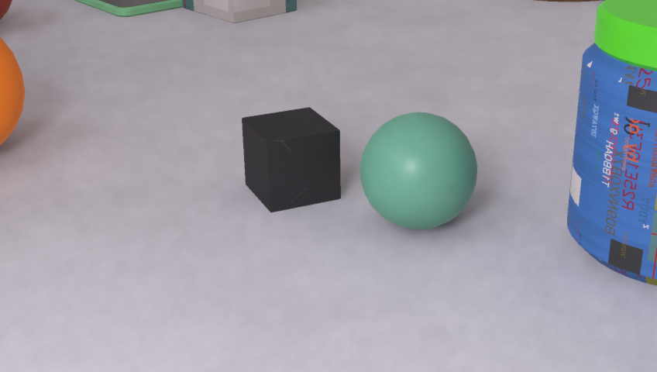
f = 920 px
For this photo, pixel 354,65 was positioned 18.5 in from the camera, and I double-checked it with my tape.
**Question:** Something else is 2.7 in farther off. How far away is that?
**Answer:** That comes to 21.2 in.

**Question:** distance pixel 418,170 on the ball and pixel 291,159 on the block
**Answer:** It comes to 2 in.

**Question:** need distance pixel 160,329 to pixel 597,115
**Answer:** I get 5.3 in.

